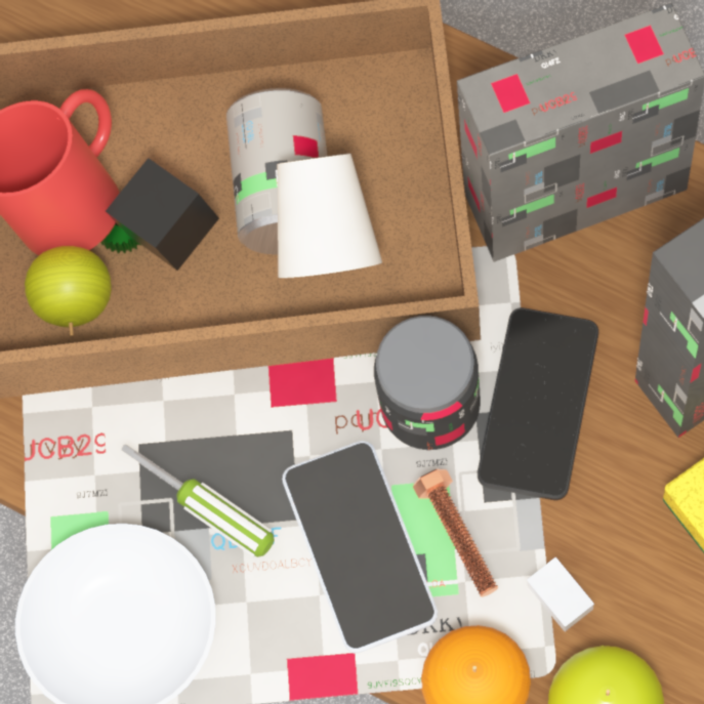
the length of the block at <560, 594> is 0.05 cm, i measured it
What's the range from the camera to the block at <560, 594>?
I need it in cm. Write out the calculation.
0.05 cm can't be right, so I'll go by the picture.
Actual size: about 4.6 cm
Edge pixels: (540, 570), (580, 618)
Size in pixels = sqrt((580 - 540)^2 + (618 - 570)^2) = 62 px
Focal length: about 2290 px
Depth = focal length * actual size / size in pixels = 2290 * 4.6 / 62 = 169.9 cm
